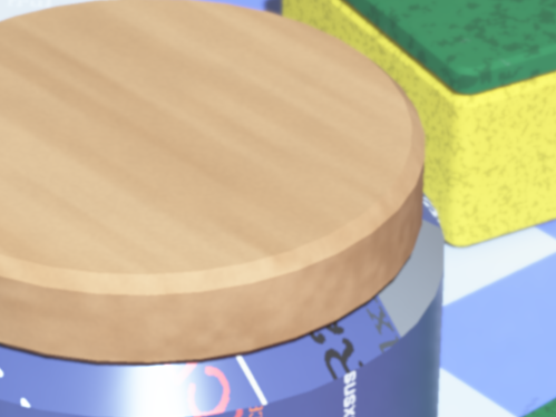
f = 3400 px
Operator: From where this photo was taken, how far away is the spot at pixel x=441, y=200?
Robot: About 65.9 centimeters.
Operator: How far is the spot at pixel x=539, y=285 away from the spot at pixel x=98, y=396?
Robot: About 20.2 centimeters.
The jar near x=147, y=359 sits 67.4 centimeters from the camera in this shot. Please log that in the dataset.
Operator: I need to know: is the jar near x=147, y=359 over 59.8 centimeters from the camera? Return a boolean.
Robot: True
